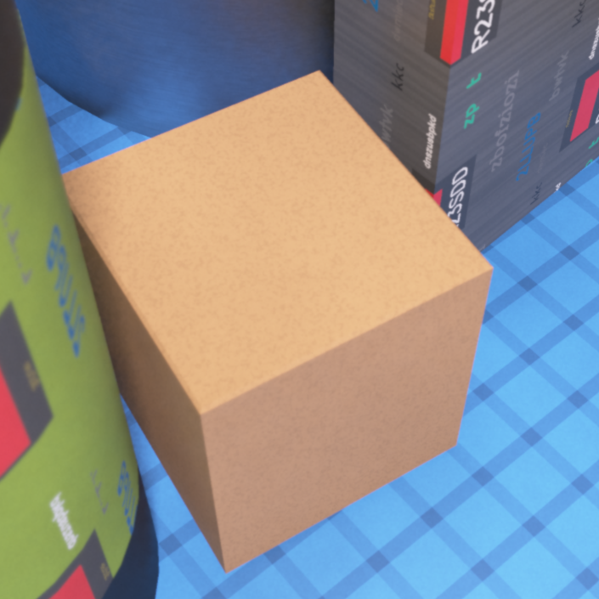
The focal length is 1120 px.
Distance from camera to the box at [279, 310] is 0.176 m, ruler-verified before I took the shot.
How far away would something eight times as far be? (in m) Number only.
1.408

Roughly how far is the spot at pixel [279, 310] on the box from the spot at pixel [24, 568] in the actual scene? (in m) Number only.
0.054

